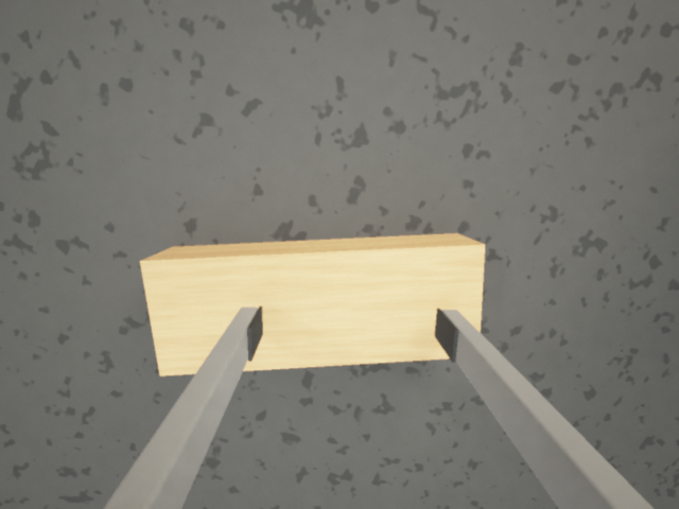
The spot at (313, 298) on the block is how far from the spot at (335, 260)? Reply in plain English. About 1.9 centimeters apart.
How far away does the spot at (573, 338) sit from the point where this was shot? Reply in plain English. Depth: 18.6 centimeters.
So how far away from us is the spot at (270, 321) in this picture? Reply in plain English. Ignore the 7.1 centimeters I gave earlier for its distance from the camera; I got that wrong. Looks like 14.4 centimeters.
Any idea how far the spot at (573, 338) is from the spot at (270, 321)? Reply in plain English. I'd say 16.6 centimeters.
